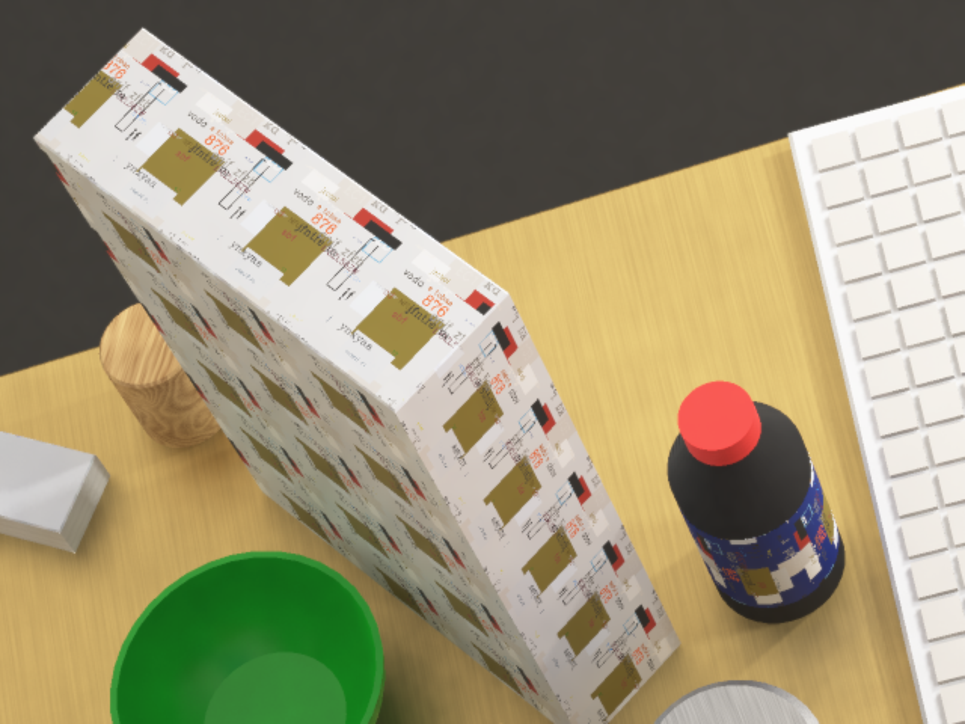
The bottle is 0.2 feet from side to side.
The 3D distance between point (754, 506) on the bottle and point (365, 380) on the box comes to 0.8 feet.
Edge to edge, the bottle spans 0.2 feet.
